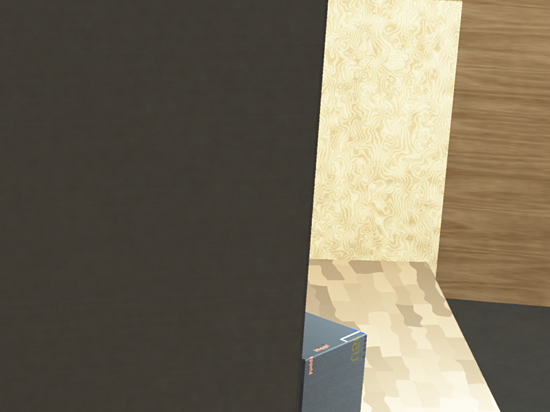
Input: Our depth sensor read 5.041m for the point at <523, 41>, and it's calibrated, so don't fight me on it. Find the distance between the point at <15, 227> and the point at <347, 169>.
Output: About 1.255m
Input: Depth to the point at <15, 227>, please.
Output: About 1.312m
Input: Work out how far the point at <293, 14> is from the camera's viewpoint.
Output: About 1.324m
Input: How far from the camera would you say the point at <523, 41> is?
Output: 5.041m
